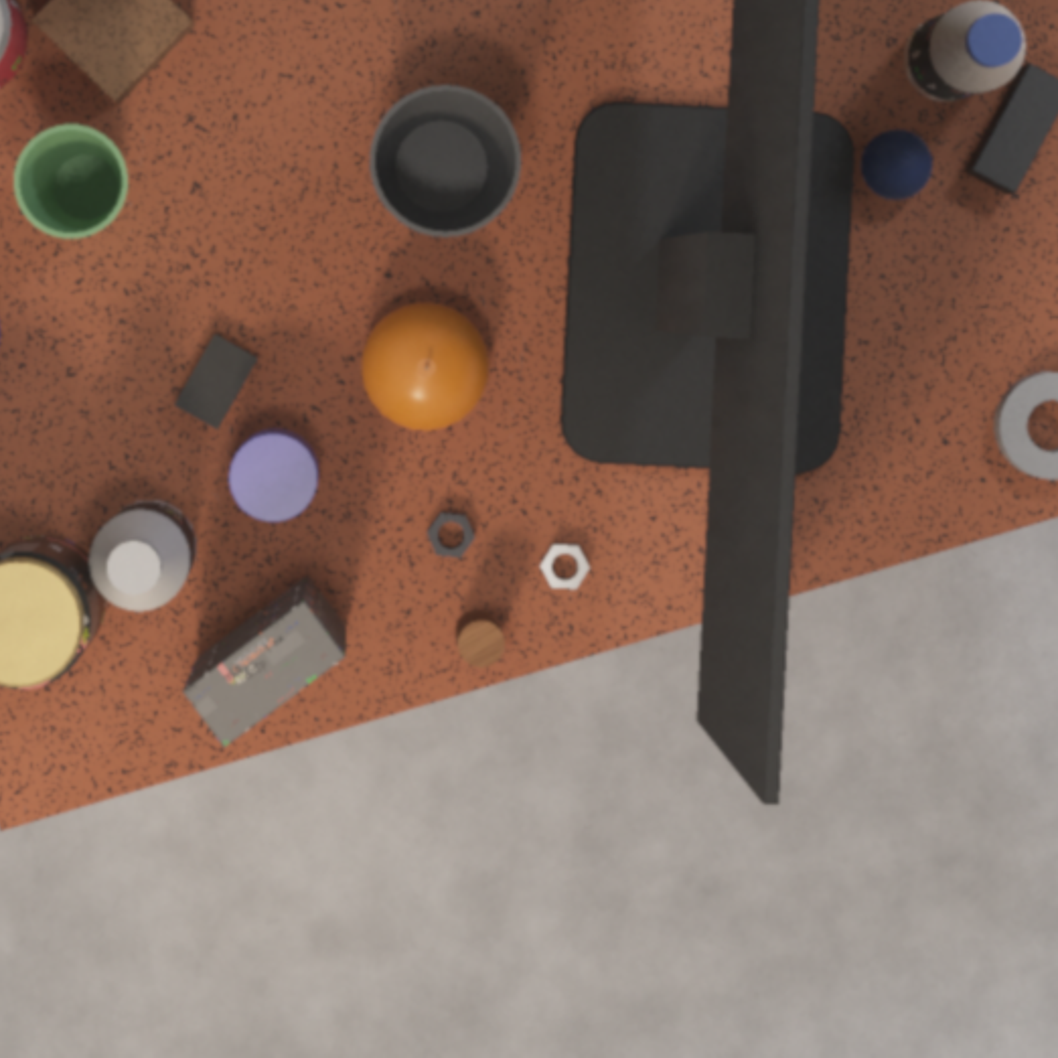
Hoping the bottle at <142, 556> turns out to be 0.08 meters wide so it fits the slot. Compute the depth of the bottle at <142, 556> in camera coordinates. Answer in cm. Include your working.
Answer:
Physical size ~ 6.7 cm
Opposite edges: (104, 595), (183, 516)
Apparent size = sqrt((183 - 104)**2 + (595 - 516)**2) = 112 px
Focal length ~ 3320 px
Depth = focal length * physical size / apparent size = 3320 * 6.7 / 112 = 198.6 cm
